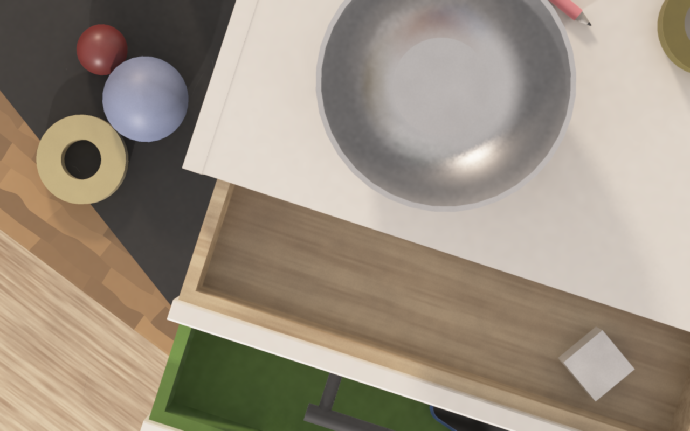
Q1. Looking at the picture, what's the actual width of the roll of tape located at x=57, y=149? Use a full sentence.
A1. Edge to edge, the roll of tape located at x=57, y=149 spans 7.2 cm.

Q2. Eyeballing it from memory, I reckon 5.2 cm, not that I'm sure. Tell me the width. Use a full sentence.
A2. Width-wise, the roll of tape located at x=57, y=149 comes in at 7.2 cm.

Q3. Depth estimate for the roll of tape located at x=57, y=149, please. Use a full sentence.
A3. The depth of the roll of tape located at x=57, y=149 is 153.9 cm.

